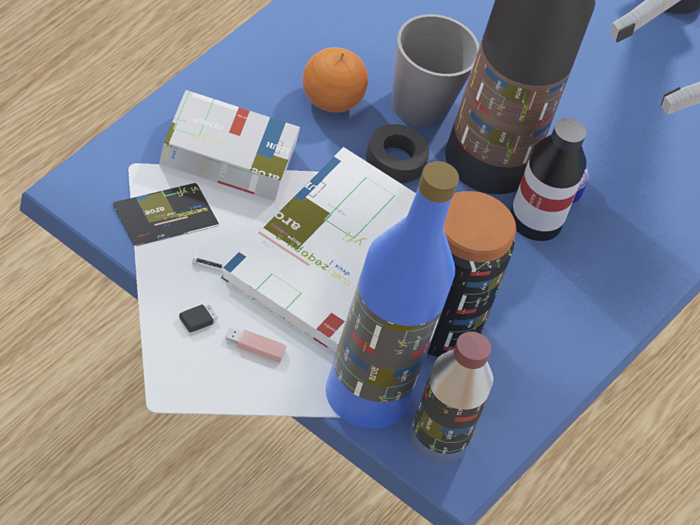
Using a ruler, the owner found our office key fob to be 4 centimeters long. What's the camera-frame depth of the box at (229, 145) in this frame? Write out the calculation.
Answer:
Actual span ≈ 11.5 cm
Edges: (170, 126), (288, 164)
Span in pixels = √((288 - 170)² + (164 - 126)²) = 124 px
Focal length ≈ 2750 px
Depth = focal length × actual span / span in pixels = 2750 × 11.5 / 124 = 255.0 cm
